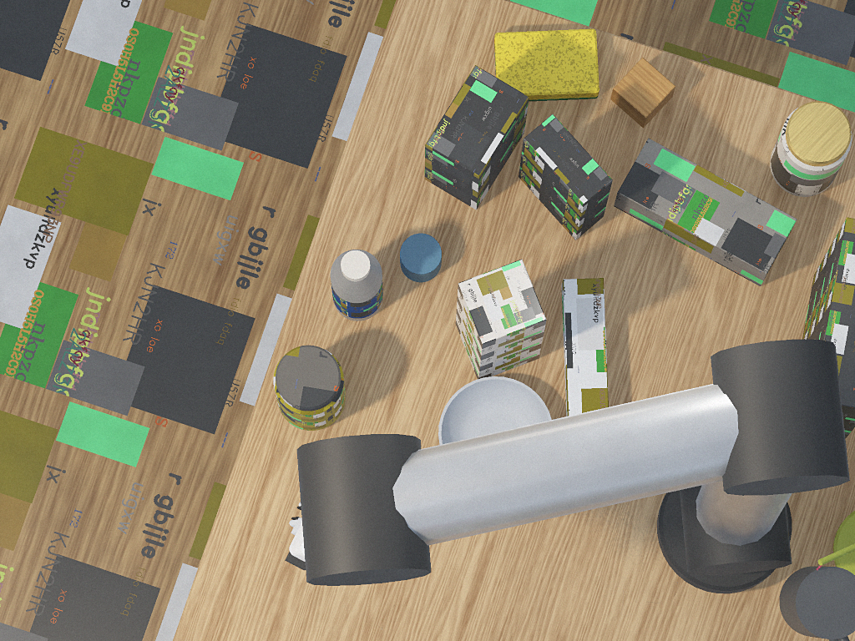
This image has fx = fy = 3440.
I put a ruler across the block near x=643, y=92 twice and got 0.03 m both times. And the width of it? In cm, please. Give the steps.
Real size ≈ 3.0 cm (given)
So the width is 3.0 cm.
